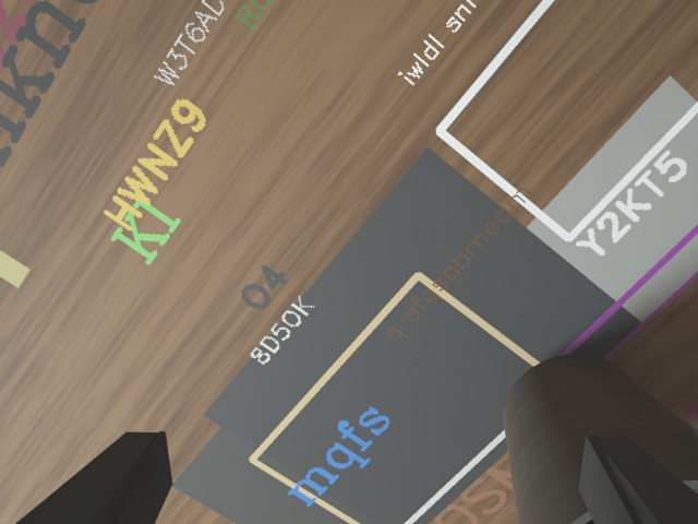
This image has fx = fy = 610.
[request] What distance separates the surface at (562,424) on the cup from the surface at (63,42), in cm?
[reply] 21.8
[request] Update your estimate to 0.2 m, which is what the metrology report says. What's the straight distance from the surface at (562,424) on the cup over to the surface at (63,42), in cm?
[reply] 20
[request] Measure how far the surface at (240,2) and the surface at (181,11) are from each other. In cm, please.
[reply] 1.9
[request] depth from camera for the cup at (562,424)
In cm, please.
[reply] 19.4
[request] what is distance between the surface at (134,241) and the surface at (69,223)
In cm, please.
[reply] 2.3
